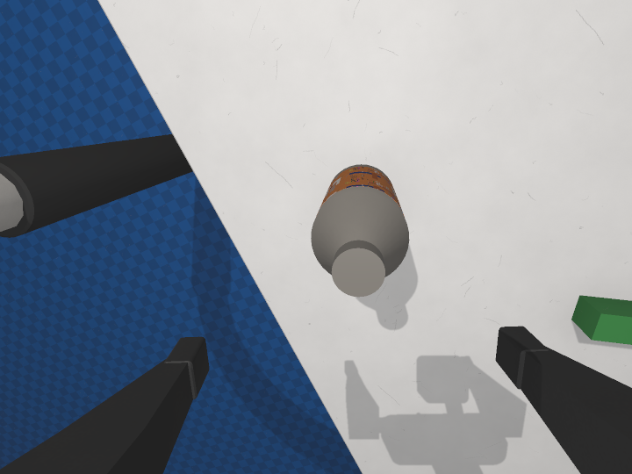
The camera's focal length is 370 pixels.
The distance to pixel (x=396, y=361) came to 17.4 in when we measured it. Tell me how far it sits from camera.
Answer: 17.4 in
